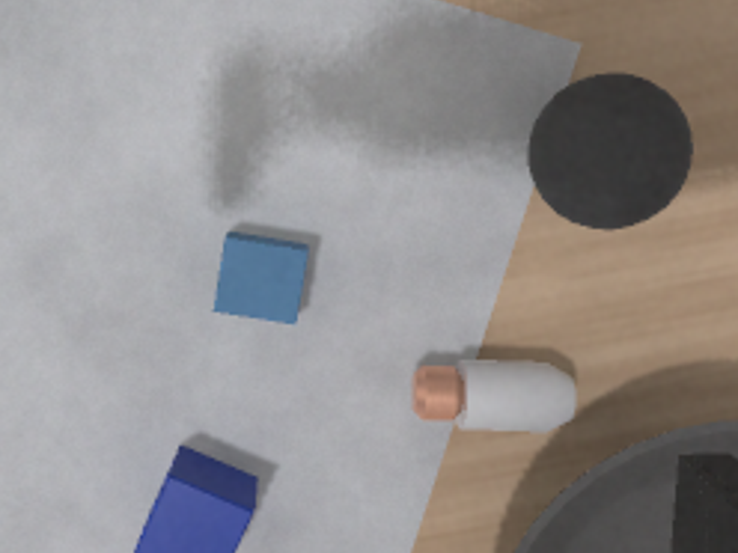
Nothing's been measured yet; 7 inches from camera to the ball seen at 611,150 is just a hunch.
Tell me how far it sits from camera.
9.3 inches
